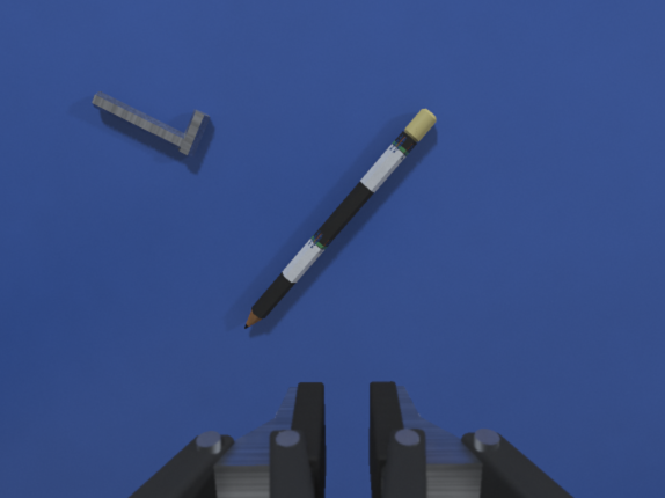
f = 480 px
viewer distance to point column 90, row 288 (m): 0.22
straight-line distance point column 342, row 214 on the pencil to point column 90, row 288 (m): 0.12
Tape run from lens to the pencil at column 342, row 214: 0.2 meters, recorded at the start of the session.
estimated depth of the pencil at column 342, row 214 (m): 0.2
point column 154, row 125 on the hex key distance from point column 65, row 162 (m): 0.05
